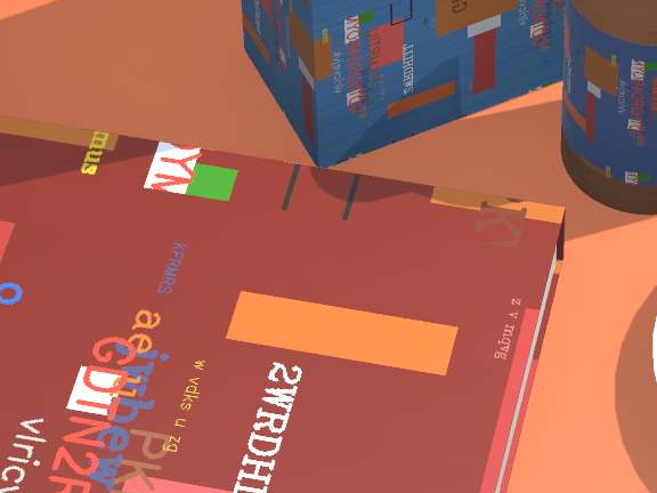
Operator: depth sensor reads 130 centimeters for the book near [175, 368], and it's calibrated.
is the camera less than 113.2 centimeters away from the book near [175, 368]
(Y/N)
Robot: N.
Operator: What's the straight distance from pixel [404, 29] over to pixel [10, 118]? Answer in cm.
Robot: 15.8
